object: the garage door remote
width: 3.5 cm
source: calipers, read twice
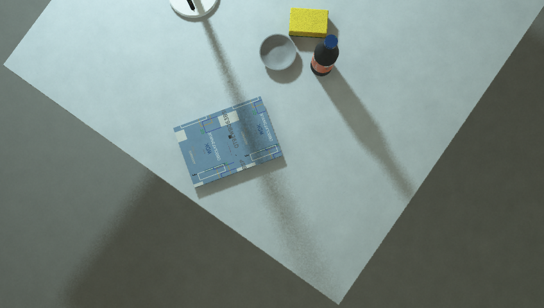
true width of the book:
16.9 cm
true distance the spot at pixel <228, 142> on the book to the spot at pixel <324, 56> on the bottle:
34.5 cm
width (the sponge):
10.1 cm
